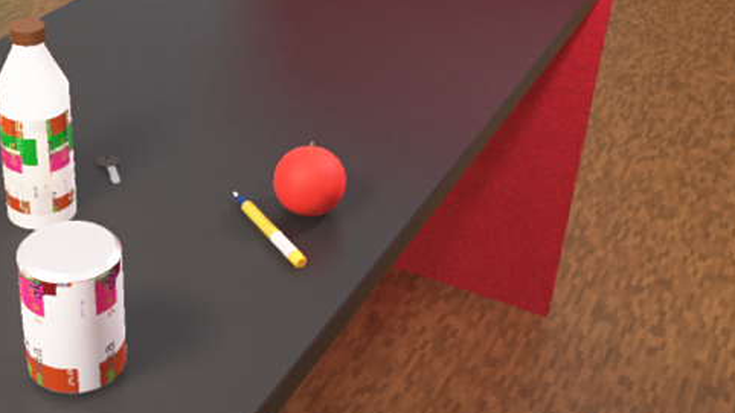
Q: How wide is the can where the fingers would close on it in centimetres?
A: 7.1
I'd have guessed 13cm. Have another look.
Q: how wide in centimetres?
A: 7.1
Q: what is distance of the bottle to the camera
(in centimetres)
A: 95.6
